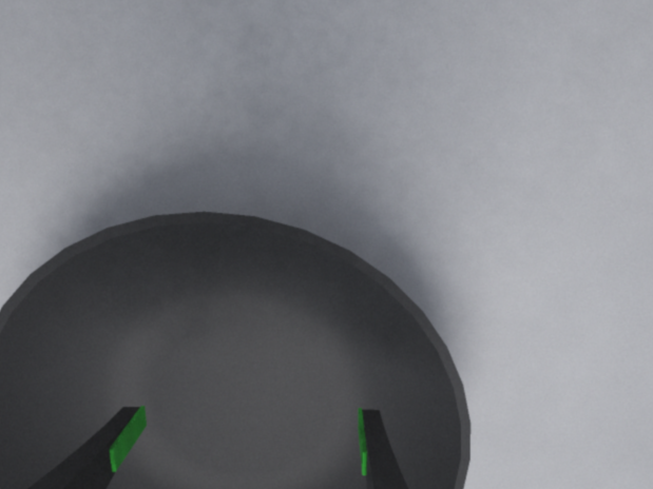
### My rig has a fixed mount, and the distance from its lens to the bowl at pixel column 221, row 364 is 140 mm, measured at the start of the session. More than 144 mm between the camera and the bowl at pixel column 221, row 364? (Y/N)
N

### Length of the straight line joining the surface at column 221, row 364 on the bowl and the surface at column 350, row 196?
73 mm

